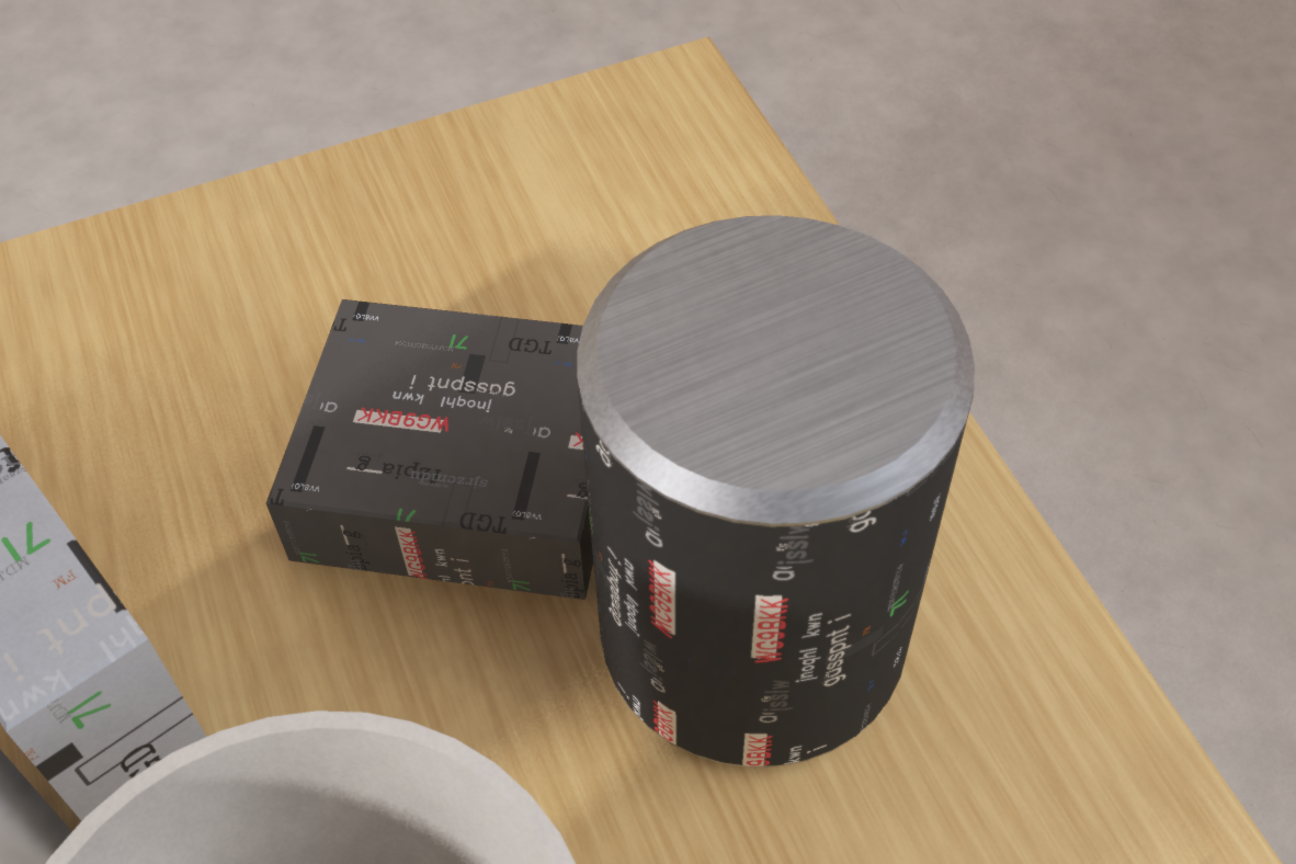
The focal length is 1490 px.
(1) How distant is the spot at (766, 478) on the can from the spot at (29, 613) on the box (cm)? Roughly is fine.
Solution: 14 cm
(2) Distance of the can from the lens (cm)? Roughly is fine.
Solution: 26 cm
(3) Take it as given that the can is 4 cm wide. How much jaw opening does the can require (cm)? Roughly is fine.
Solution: 4 cm
